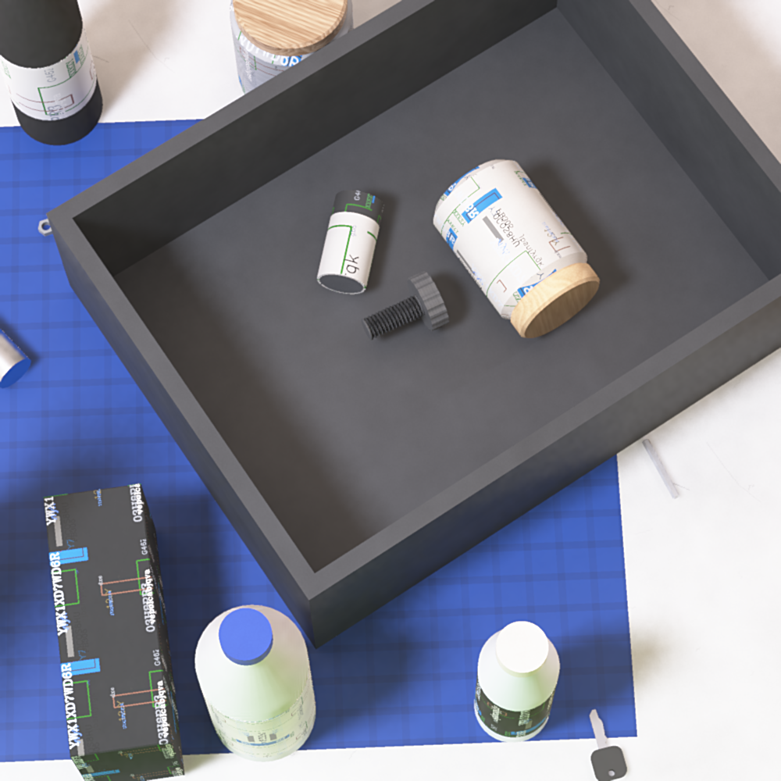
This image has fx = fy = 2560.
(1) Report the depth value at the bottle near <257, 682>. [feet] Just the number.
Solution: 4.8
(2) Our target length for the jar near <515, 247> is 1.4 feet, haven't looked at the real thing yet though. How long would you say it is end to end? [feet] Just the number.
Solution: 0.4
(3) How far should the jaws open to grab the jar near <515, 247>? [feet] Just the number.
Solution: 0.2
